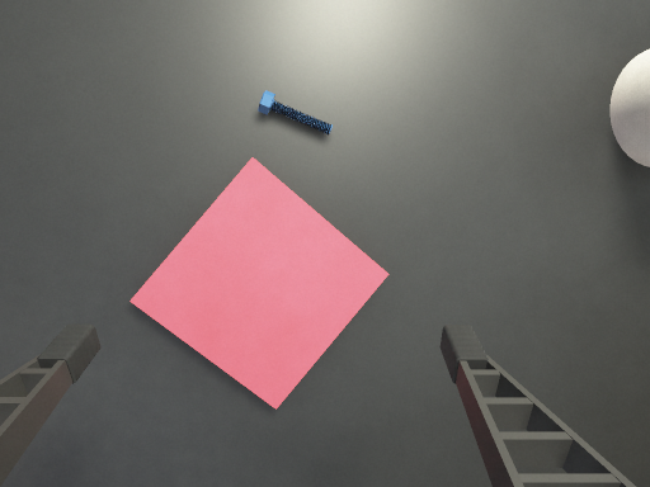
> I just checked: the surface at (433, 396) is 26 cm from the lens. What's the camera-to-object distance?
The camera is 26 cm from the surface at (433, 396).
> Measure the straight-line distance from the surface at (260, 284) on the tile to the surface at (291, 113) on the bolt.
I get 9.3 cm.
